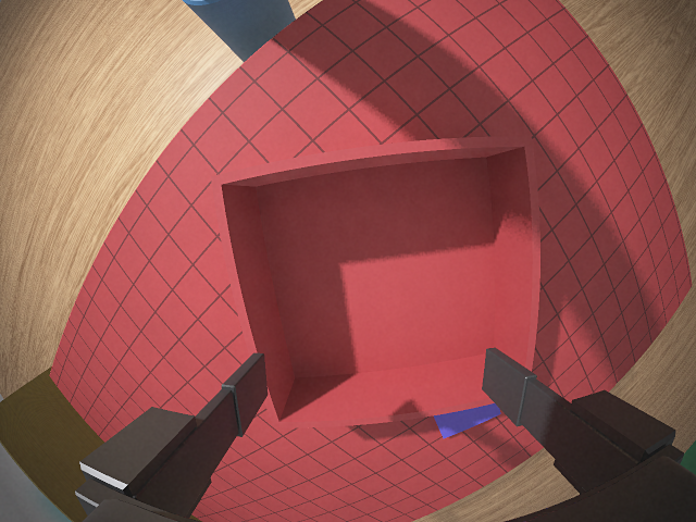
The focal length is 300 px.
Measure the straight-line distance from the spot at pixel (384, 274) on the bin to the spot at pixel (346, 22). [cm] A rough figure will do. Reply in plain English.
roughly 21 cm
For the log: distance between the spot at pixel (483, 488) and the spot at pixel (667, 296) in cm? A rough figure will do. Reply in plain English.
Somewhere around 174 cm.
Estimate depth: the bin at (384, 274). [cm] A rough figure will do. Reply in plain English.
It's roughly 23 cm from the lens.
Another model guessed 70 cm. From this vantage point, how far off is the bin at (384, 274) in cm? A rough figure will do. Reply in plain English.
Maybe 23 cm.
